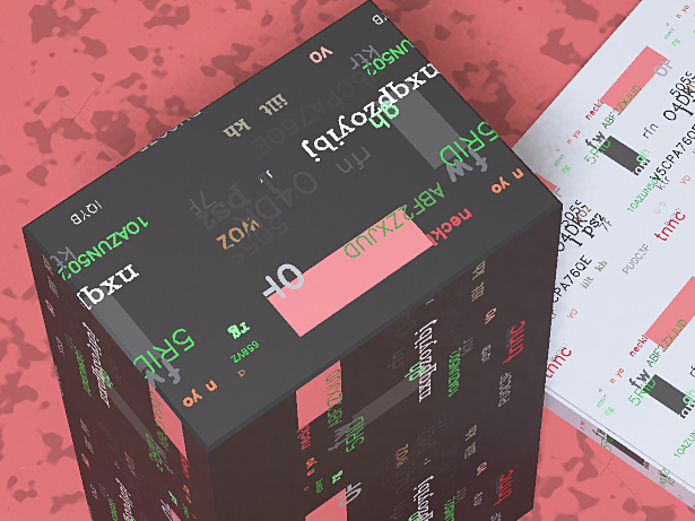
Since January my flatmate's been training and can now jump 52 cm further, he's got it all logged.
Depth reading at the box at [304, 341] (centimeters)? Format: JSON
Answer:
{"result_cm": 58.5}
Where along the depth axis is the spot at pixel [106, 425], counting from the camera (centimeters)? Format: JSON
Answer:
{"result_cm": 64.5}
